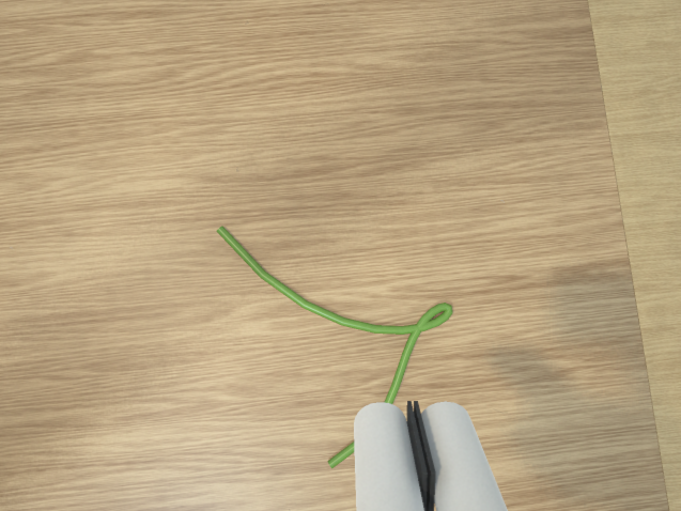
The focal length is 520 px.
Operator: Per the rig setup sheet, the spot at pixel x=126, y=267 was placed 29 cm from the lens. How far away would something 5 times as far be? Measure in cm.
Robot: 145 cm
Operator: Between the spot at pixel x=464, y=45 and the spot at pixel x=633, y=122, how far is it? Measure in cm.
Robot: 81.9 cm
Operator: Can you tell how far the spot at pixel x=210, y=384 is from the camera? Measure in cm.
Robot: 28.4 cm
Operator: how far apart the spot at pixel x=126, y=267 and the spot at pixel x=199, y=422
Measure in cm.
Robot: 9.5 cm
